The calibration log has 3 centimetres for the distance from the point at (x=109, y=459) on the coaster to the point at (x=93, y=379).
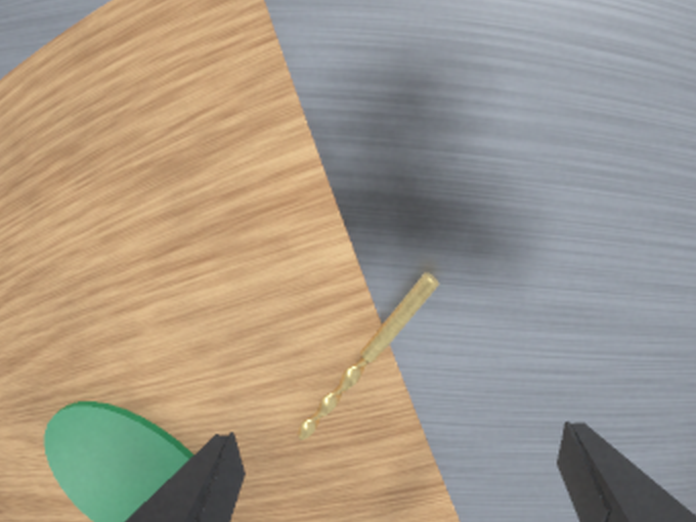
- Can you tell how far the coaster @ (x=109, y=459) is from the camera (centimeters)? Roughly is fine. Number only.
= 14
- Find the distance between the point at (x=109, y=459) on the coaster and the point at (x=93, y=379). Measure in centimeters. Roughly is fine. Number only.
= 3
